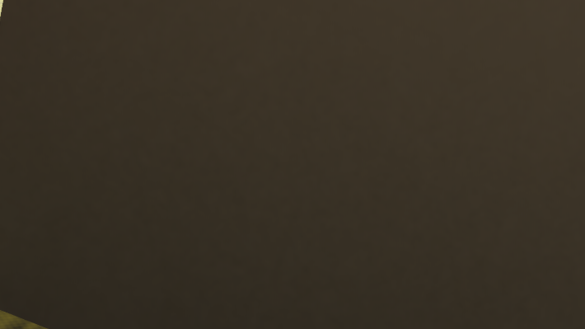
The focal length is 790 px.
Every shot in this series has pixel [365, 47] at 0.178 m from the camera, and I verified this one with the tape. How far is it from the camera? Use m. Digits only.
0.178
